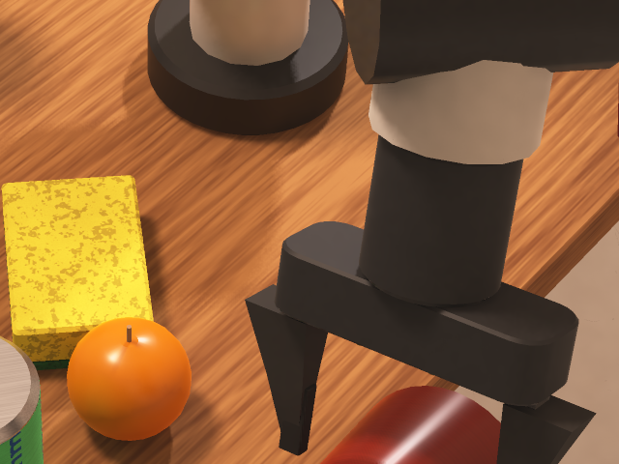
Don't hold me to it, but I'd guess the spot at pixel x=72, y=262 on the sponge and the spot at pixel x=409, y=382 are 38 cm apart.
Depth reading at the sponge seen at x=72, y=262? Somewhere near 124.1 cm.
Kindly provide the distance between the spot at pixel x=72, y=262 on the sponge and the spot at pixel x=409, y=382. approx 18.5 cm
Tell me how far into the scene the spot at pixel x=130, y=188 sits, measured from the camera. That's 128.1 cm.
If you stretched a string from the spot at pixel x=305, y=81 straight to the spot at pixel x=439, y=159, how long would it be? That's roughly 43.4 cm.
